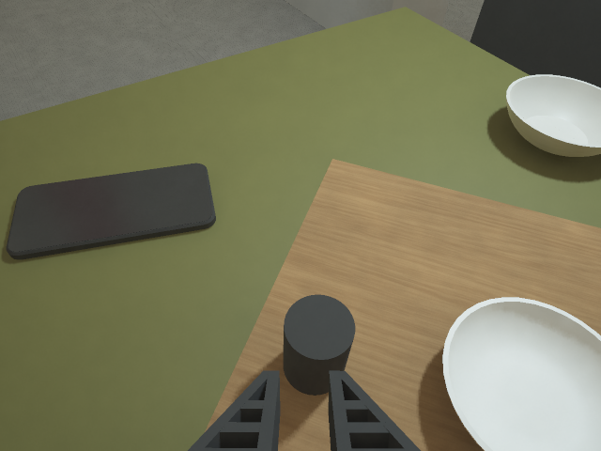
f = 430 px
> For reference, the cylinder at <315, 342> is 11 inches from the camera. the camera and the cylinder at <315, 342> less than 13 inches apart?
yes
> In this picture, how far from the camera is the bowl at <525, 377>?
13 inches
